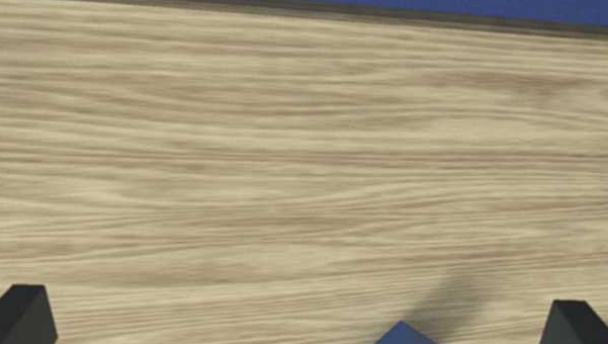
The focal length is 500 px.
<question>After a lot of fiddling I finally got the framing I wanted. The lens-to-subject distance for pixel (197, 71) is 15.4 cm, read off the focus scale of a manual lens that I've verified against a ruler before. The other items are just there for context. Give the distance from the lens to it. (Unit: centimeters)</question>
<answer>15.4 cm.</answer>
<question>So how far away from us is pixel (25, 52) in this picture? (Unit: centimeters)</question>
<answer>14 cm.</answer>
